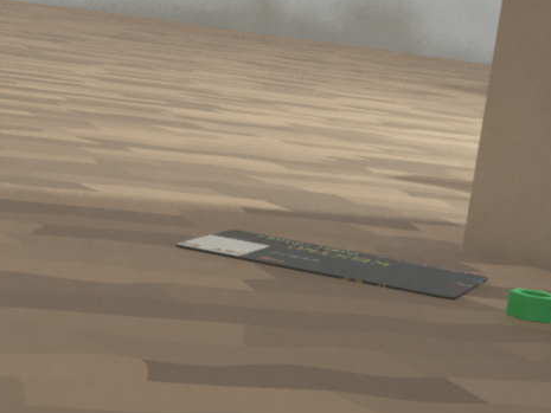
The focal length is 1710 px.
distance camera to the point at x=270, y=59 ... 217.8 centimeters
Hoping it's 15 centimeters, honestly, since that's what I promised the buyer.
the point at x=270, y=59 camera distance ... 217.8 centimeters
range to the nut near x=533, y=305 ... 46.7 centimeters
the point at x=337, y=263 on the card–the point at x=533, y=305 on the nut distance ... 7.3 centimeters
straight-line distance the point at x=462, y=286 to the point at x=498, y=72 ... 11.4 centimeters
